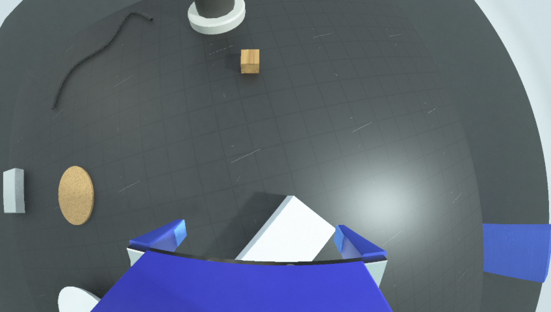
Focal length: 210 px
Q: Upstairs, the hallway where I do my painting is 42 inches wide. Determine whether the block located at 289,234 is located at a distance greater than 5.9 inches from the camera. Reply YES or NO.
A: YES
